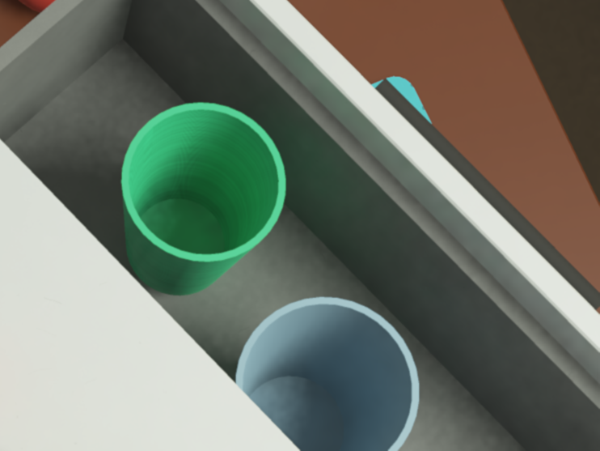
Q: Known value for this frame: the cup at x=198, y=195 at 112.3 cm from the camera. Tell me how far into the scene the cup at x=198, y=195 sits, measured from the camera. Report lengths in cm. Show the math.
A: Distance ≈ 112.3 cm (given)
So the depth is 112.3 cm.
